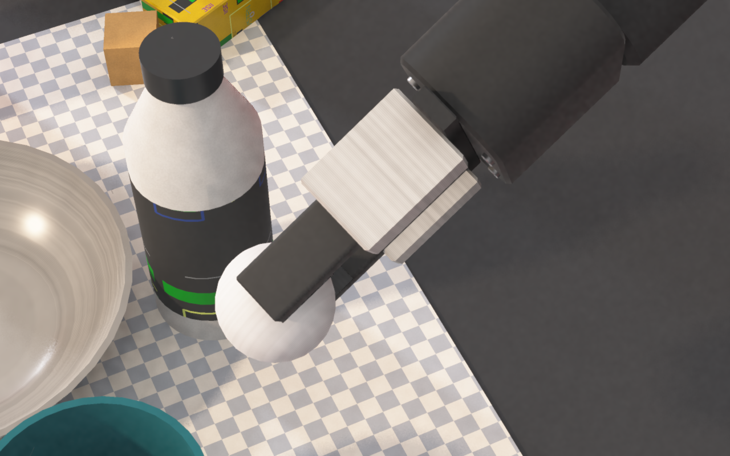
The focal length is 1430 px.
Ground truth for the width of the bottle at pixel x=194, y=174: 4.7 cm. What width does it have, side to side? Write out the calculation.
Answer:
Physical size = 4.7 cm (as stated)
No estimate is needed, so the answer is 4.7 cm.
